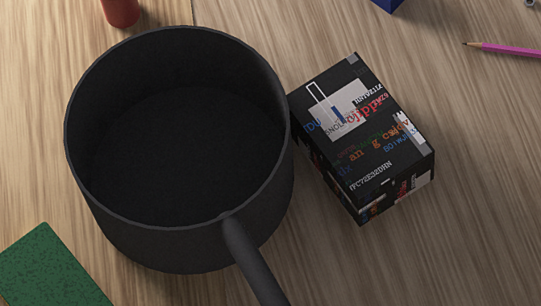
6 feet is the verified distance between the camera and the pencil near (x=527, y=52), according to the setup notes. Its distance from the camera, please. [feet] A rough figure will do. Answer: 6 feet from the camera.
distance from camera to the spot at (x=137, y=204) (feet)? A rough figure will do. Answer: It's 6 feet away.
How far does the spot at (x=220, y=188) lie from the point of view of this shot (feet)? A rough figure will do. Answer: The camera is 6 feet from the spot at (x=220, y=188).
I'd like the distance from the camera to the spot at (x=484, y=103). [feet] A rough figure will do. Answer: That's 6 feet.
